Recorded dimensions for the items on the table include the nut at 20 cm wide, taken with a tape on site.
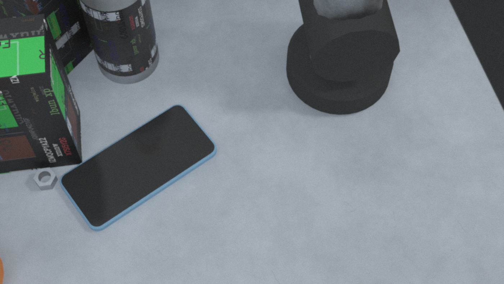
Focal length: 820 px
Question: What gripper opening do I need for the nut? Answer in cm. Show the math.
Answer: 20 cm can't be right, so I'll go by the picture.
Distance from the camera ≈ 80.6 cm
Endpoints: (37, 185), (53, 172)
Size in the image = √((53 - 37)² + (185 - 172)²) = 21 px
Real size = distance from the camera × size in the image / focal length = 80.6 × 21 / 820 = 2.1 cm
